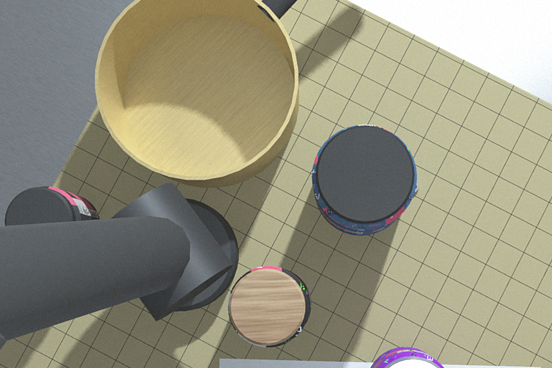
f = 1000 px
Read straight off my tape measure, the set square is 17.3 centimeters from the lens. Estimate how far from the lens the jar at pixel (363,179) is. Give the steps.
Real span ≈ 9.2 cm
Opposite edges: (324, 217), (401, 140)
Span in the image = √((401 − 324)² + (217 − 140)²) = 109 px
Distance from the camera = focal length × real span / span in the image = 1000 × 9.2 / 109 = 84.4 cm
